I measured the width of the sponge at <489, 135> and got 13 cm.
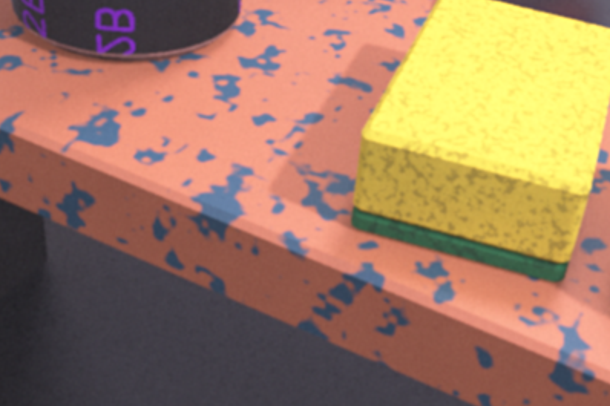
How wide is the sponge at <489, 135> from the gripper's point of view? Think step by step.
True size = 13.0 cm (given)
There's nothing to calculate: the width is 13.0 cm.
